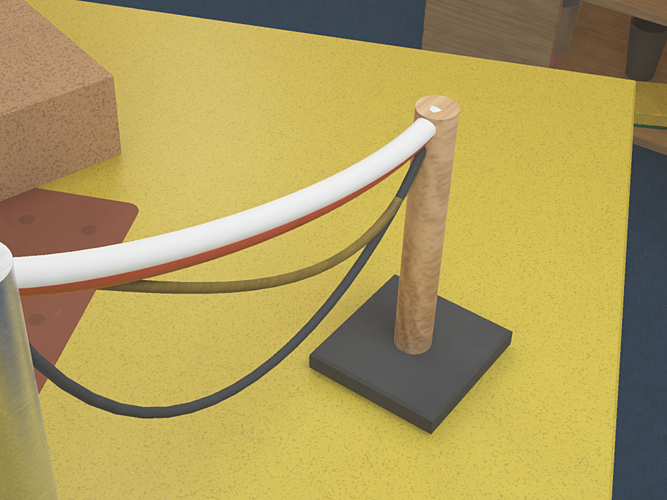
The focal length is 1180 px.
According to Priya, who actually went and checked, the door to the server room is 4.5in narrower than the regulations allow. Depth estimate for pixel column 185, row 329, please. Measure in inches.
30.2in
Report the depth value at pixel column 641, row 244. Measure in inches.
76.9in
